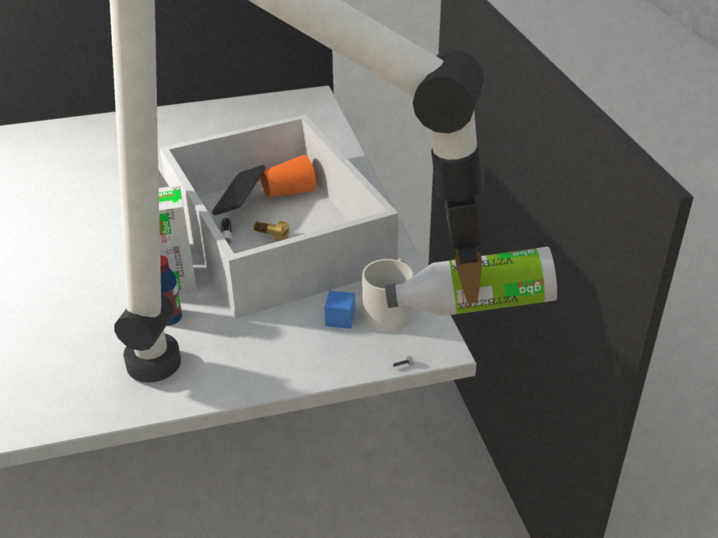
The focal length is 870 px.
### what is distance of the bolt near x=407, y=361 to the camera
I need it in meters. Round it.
1.34

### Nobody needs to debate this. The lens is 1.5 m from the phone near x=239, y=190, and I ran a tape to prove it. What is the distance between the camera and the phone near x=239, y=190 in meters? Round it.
1.5

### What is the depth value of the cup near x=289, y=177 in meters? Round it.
1.54

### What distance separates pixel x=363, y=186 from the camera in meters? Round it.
1.41

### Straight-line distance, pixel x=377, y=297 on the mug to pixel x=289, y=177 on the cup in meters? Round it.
0.38

